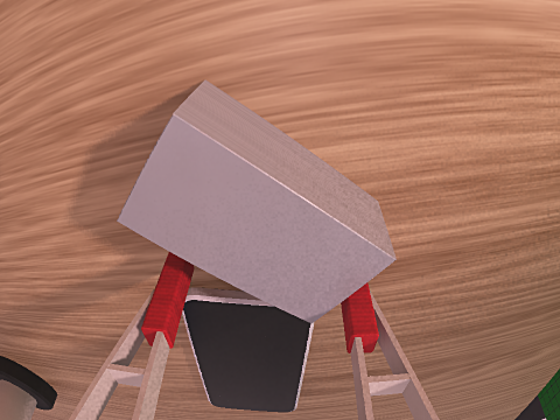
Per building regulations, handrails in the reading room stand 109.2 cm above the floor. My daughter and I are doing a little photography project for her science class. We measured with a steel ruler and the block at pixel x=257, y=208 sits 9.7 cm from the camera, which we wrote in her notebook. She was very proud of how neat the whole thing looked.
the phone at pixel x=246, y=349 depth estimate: 18.7 cm.
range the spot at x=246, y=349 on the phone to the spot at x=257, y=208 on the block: 12.1 cm.
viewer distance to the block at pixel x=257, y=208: 9.7 cm.
